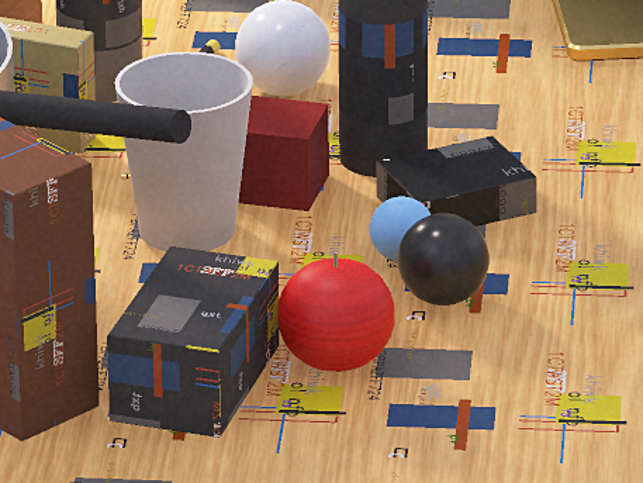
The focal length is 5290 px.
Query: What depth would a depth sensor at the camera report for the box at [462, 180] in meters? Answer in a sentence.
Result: Its depth is about 3.53 m.
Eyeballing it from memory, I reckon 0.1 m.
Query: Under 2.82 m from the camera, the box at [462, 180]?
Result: no
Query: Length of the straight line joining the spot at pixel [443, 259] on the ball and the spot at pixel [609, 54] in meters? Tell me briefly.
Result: 0.4 m
